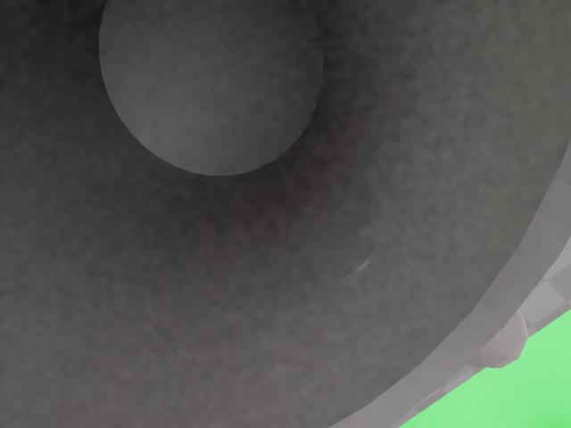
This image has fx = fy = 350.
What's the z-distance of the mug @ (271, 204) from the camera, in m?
0.077 m
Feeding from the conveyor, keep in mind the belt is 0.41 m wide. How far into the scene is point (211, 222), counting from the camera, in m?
0.078 m
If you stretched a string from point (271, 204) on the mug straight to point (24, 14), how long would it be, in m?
0.057 m
